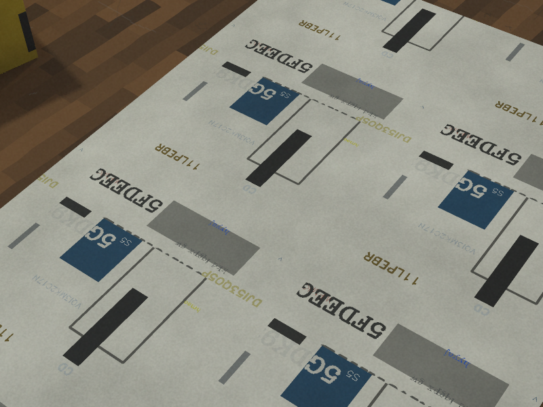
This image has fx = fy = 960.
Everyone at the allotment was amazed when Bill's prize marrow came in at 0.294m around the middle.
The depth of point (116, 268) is 0.353m.
